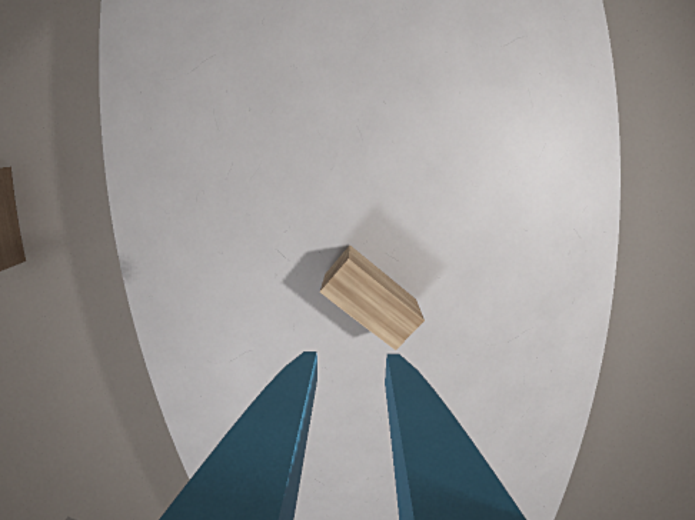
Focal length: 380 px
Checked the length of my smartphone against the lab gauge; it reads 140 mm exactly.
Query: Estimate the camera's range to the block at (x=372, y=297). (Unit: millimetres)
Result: 374
